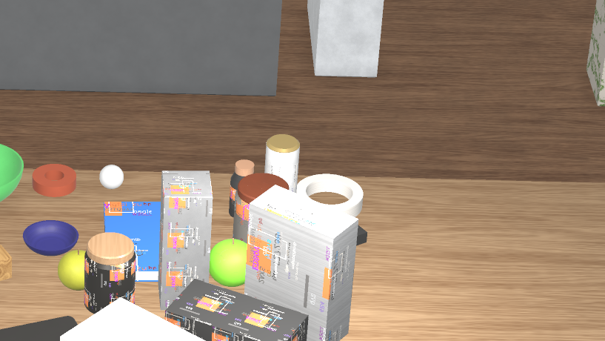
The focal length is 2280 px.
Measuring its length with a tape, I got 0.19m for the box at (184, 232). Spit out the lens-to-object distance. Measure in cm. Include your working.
Actual size = 19.0 cm (from the question)
Opposite edges: (183, 289), (187, 170)
Size in pixels = √((187 − 183)² + (289 − 170)²) = 119 px
Depth = focal length × actual size ÷ size in pixels = 2280 × 19.0 ÷ 119 = 364.0 cm
